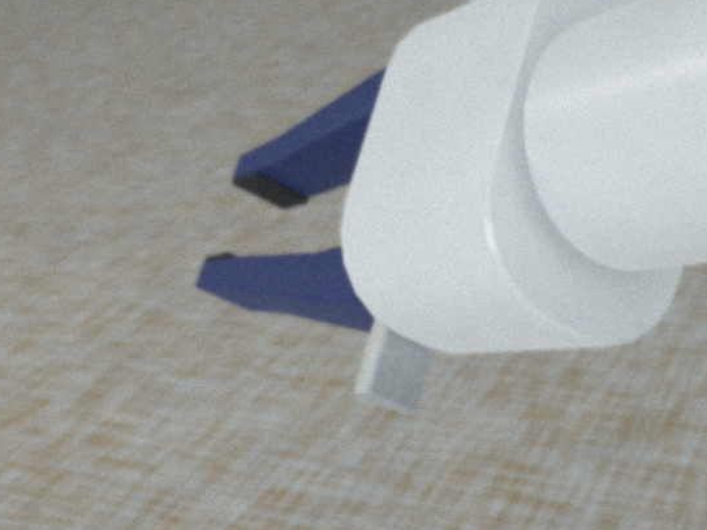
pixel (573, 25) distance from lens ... 226 mm
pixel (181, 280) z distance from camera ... 1156 mm
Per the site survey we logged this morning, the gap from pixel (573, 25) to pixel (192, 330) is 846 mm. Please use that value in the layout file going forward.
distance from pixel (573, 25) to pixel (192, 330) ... 846 mm
